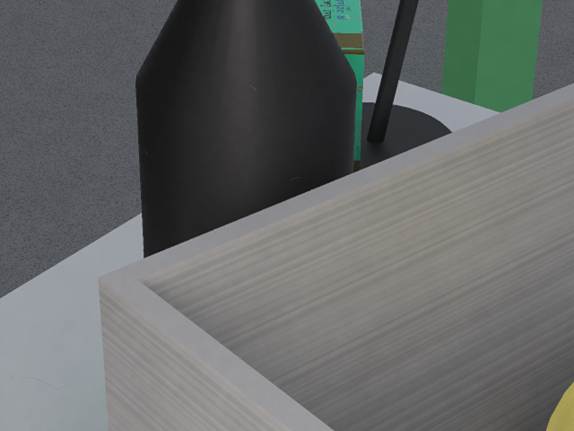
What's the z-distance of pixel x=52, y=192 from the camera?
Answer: About 2411 millimetres
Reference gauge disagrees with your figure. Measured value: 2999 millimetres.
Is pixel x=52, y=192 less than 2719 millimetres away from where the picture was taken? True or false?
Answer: False
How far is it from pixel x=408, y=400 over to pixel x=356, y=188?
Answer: About 149 millimetres
